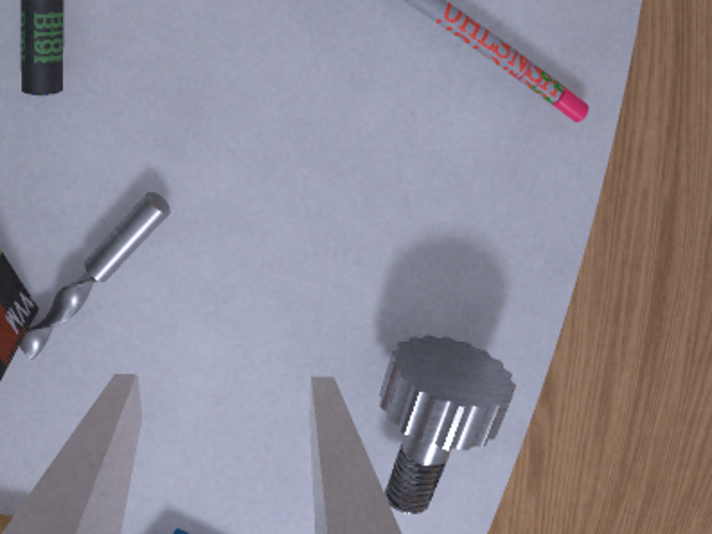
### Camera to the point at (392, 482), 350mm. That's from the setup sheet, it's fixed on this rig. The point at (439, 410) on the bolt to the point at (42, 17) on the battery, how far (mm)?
227

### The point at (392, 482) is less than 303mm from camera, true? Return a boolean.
false

